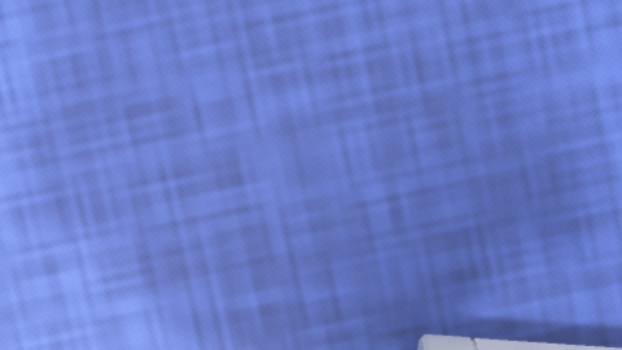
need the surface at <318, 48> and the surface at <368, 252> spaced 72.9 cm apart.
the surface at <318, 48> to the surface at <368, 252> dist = 4.3 cm.
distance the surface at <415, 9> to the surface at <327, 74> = 2.2 cm.
